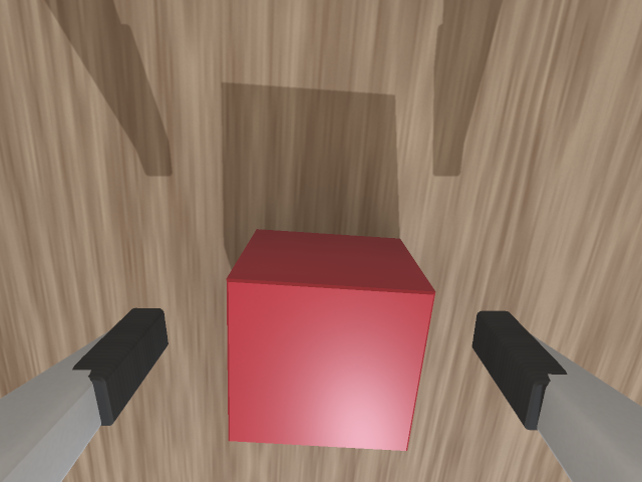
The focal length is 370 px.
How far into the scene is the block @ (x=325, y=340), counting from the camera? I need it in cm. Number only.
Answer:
9.7
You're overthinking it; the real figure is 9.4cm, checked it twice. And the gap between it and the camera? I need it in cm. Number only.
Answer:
9.4
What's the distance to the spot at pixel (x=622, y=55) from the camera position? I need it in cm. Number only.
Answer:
11.4
